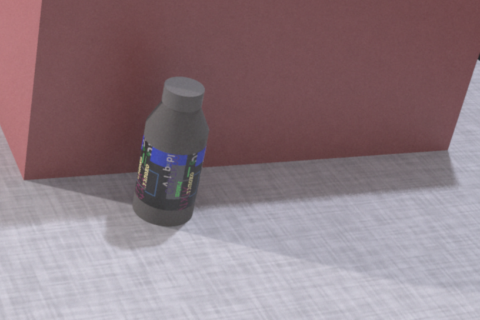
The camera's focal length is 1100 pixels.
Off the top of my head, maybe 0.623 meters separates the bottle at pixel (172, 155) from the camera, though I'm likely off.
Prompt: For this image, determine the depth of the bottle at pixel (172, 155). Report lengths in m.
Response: 0.809 meters.

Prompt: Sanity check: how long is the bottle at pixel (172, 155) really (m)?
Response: 0.115 meters.

